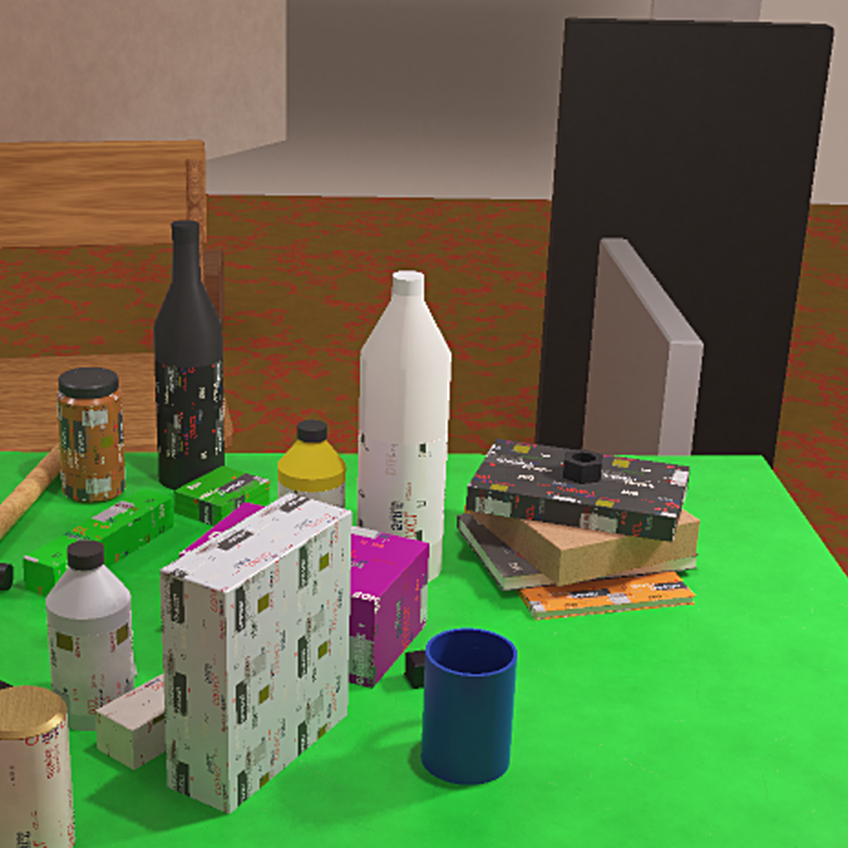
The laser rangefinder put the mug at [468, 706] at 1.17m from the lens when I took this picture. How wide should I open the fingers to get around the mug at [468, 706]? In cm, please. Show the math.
Distance from the camera = 117.0 cm (from the question)
Edges: (422, 705), (512, 708)
Size in pixels = √((512 - 422)² + (708 - 705)²) = 90 px
Focal length ≈ 1480 px
Real size = distance from the camera · size in pixels / focal length = 117.0 · 90 / 1480 = 7.1 cm
